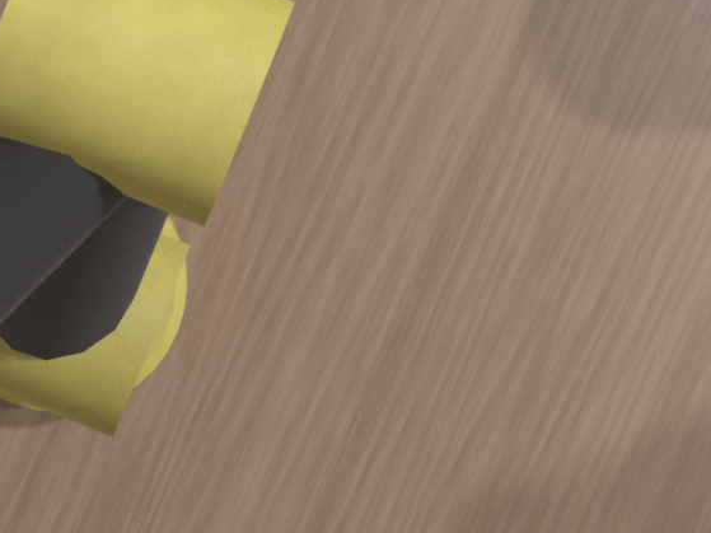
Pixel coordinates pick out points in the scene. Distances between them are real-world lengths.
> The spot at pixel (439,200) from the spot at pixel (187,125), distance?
0.45 m
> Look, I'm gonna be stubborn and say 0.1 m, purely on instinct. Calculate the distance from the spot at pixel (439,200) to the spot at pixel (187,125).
0.45 m
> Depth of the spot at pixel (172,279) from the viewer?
1.83 m
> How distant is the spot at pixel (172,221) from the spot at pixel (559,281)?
0.15 m
